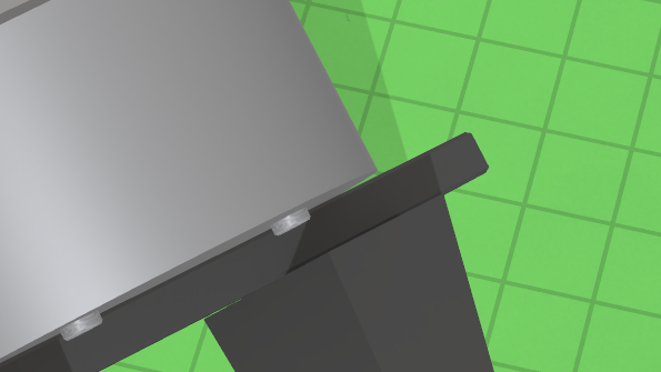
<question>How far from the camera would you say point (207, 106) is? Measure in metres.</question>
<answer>0.374</answer>
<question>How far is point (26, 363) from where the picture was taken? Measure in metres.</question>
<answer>0.386</answer>
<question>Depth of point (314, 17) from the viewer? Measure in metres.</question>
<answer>0.65</answer>
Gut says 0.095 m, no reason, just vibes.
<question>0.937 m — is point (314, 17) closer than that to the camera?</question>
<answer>yep</answer>
